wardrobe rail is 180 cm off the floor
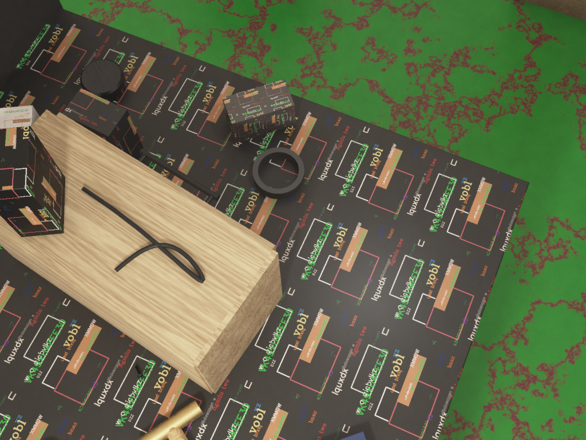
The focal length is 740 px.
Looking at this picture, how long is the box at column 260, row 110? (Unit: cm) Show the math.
Depth ≈ 136.1 cm
Opposite edges: (227, 121), (292, 100)
Span in pixels = √((292 - 227)² + (121 - 100)²) = 68 px
Actual span = depth · span in pixels / focal length = 136.1 · 68 / 740 = 12.5 cm
